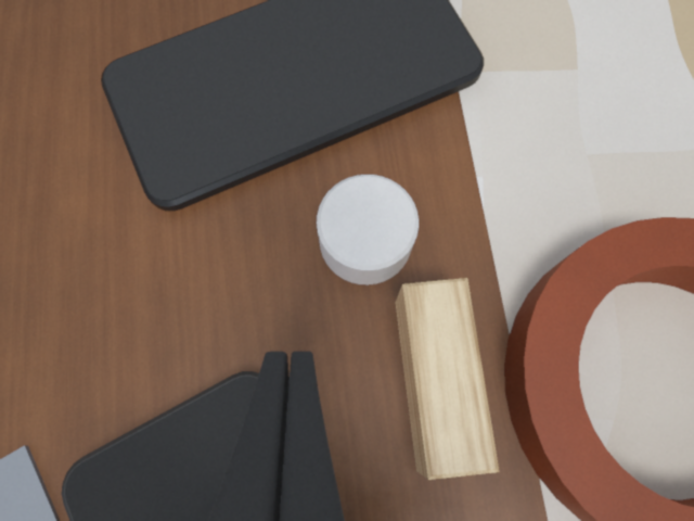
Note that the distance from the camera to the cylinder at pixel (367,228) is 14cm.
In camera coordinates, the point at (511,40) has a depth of 17.5cm.
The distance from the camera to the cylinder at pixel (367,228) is 14cm.
